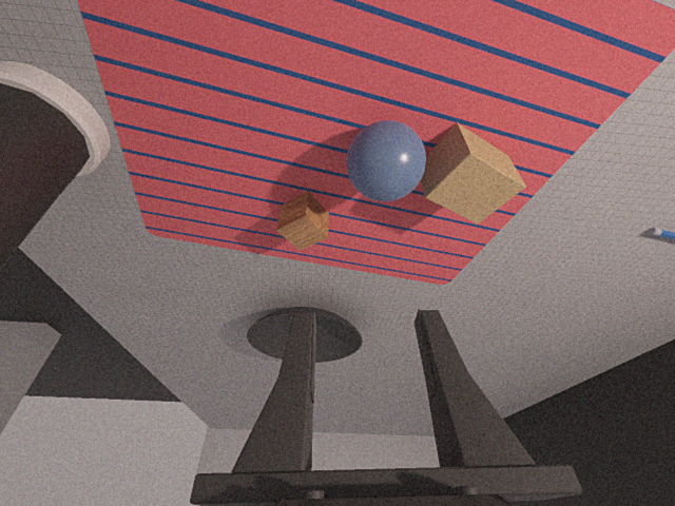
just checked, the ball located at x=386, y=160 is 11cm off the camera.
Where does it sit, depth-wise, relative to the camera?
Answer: 11cm
